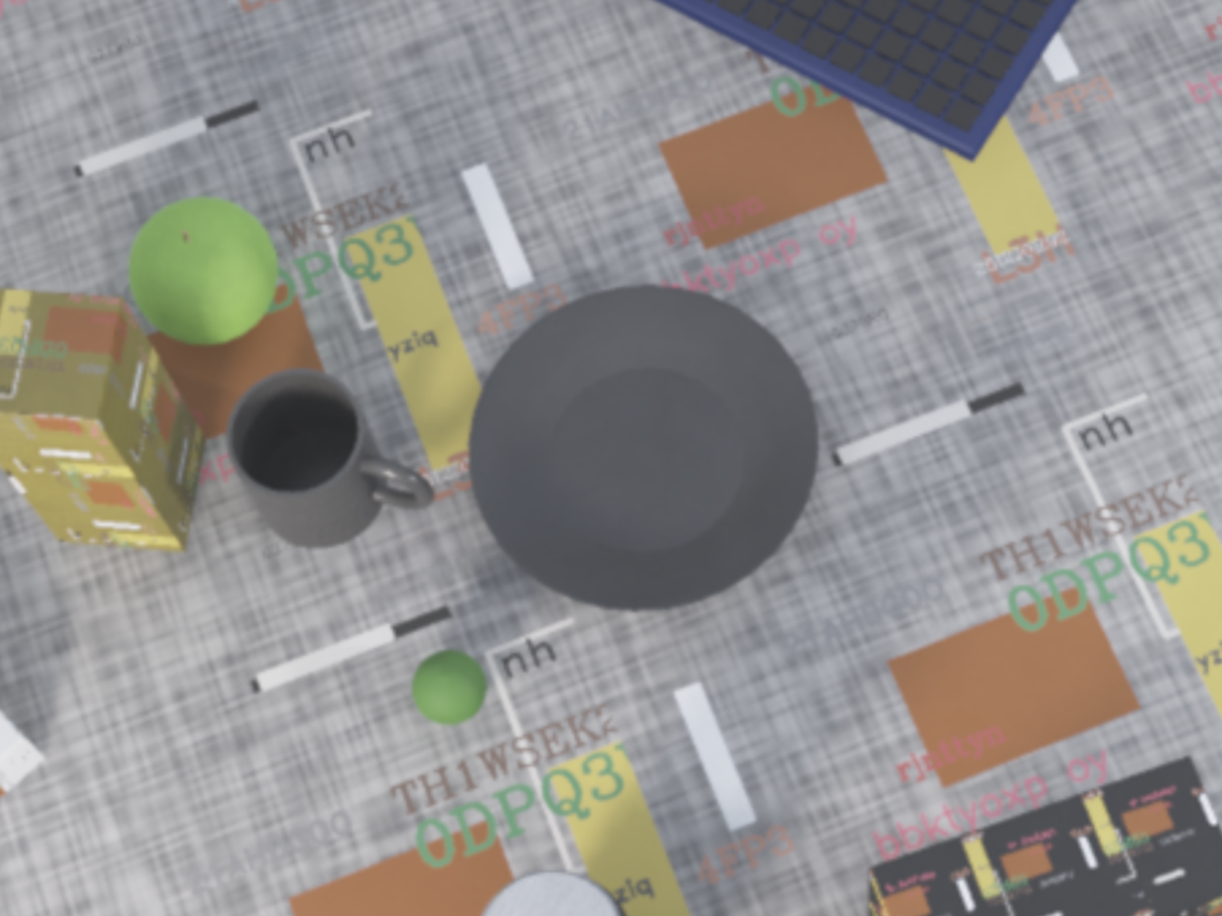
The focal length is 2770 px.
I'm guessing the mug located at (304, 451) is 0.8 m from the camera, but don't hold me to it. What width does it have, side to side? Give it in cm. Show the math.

Depth ≈ 149.1 cm
Edge pixels: (249, 388), (367, 526)
Size in pixels = sqrt((367 - 249)^2 + (526 - 388)^2) = 182 px
Actual size = depth * size in pixels / focal length = 149.1 * 182 / 2770 = 9.8 cm
